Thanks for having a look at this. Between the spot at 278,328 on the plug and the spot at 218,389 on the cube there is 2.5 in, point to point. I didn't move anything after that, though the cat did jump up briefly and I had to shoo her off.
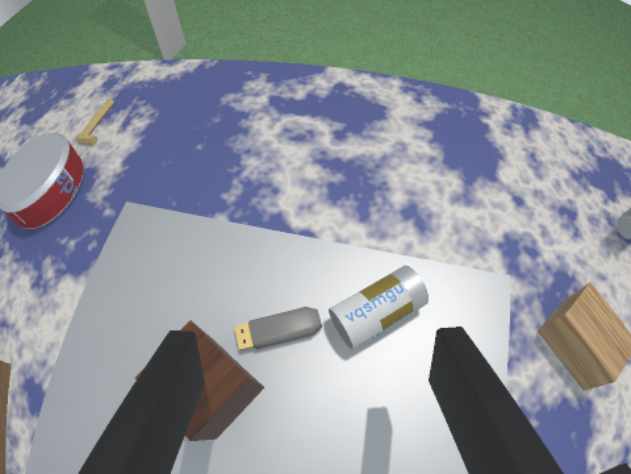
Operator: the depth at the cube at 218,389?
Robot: Approx. 7 in
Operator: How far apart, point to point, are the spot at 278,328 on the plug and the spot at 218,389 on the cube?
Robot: 2.5 in
